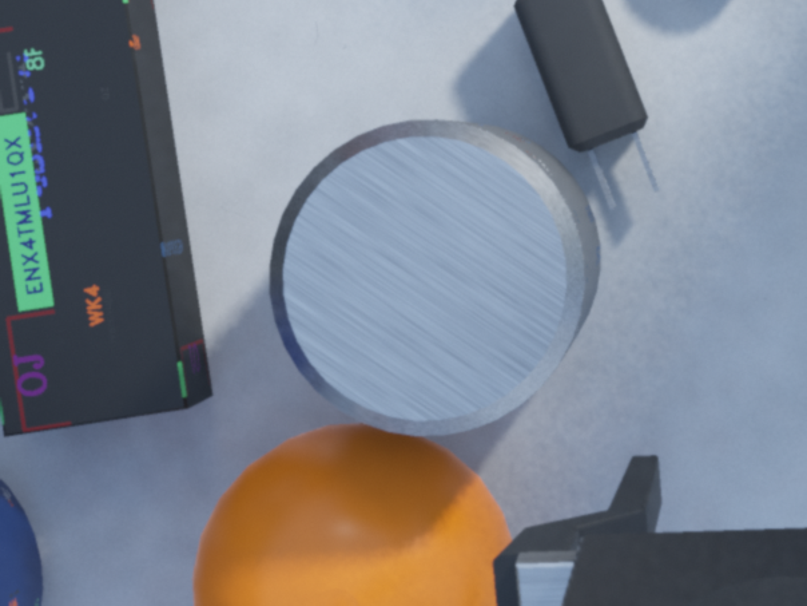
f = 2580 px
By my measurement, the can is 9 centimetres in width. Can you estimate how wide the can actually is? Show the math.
Physical size = 9.0 cm (given)
Answer: 9.0 cm
